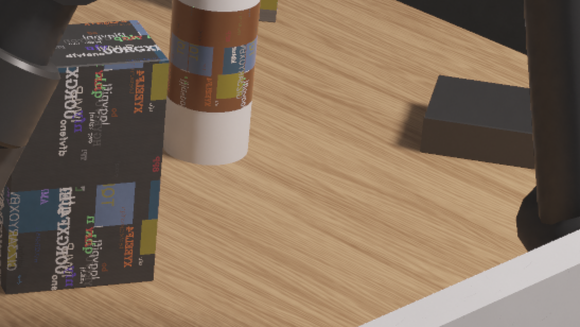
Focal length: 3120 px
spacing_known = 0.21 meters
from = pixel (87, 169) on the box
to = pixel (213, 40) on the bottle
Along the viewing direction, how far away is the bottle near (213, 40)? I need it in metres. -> Depth: 2.11 meters.
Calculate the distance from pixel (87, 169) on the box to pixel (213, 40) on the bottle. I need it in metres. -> I get 0.21 meters.
